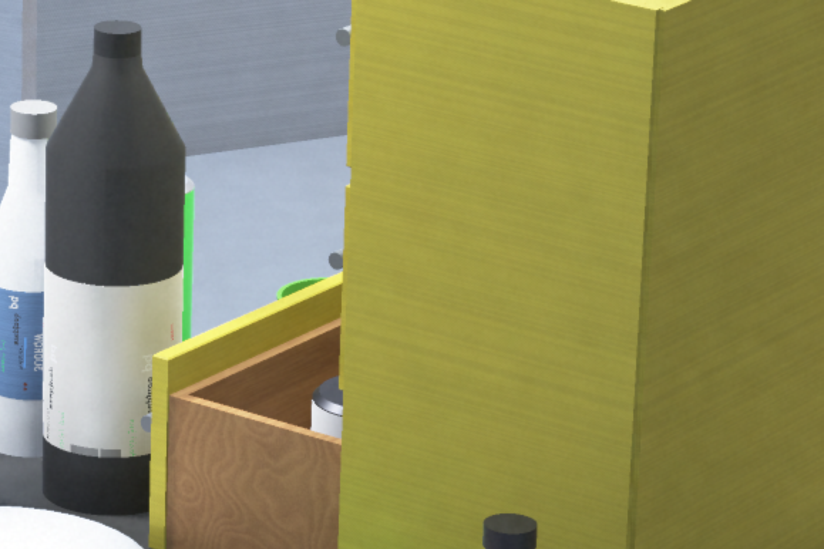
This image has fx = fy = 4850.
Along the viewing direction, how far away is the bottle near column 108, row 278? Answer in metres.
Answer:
3.03 m or so.
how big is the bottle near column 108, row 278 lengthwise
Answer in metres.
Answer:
I'd put the bottle near column 108, row 278 at 0.32 m.
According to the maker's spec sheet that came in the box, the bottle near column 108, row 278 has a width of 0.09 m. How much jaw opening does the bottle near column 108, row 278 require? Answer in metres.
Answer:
I'll go with the given 0.09 m.
